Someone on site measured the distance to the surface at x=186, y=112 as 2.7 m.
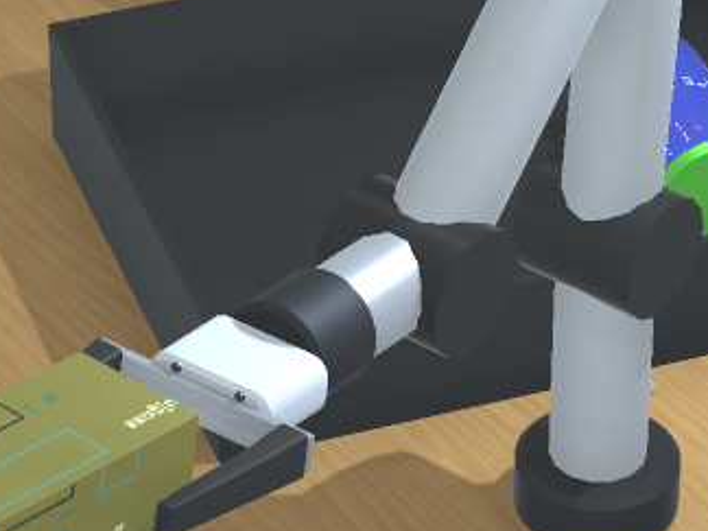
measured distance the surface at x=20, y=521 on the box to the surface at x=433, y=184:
0.3 m
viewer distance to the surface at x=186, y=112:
2.7 m
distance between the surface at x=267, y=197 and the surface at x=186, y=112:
0.1 m
